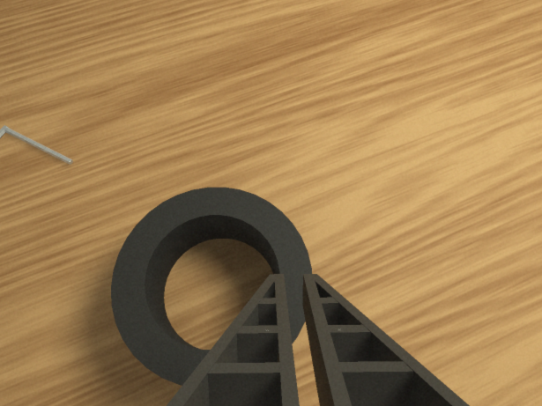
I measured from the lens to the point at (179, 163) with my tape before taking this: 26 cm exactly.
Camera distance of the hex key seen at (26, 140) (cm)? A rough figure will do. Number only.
26
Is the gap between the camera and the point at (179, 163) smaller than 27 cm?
Yes.
